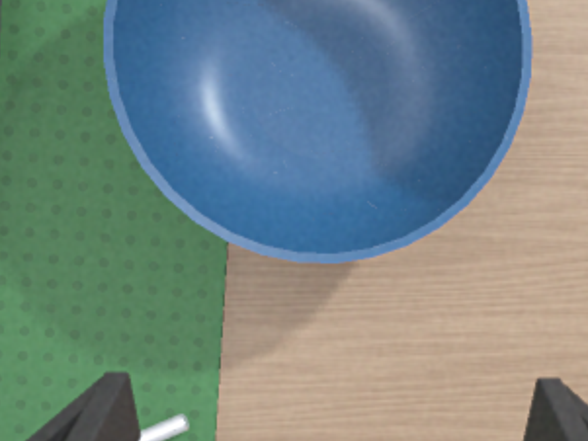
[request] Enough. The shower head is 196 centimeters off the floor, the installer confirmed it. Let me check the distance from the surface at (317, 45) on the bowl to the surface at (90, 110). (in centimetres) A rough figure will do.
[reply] 9
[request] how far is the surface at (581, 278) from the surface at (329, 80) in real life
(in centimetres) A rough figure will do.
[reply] 12
